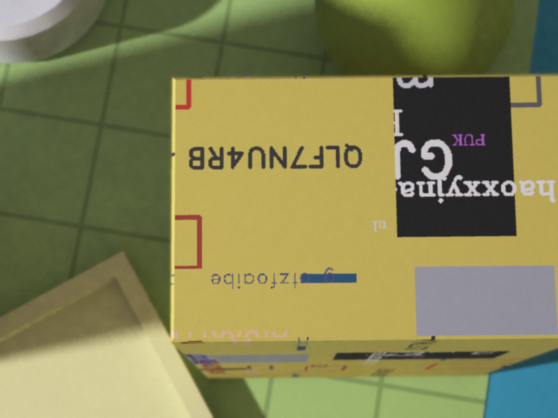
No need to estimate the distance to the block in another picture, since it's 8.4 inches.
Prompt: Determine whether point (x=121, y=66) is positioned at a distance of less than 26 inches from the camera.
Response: yes

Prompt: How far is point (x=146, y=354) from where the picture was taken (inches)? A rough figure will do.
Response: 18 inches or so.

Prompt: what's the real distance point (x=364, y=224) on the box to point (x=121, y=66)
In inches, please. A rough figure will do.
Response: They're about 8 inches apart.

